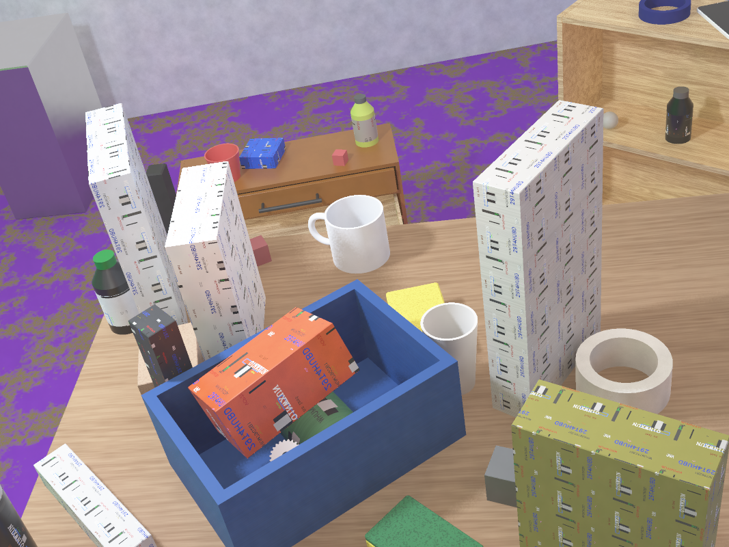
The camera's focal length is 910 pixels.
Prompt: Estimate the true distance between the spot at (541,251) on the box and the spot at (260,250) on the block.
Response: 551 mm

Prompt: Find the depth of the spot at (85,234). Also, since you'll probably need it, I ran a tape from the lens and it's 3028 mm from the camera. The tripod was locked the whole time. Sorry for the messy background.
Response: 3028 mm

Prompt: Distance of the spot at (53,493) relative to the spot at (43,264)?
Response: 1986 mm

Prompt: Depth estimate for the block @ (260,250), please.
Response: 1390 mm

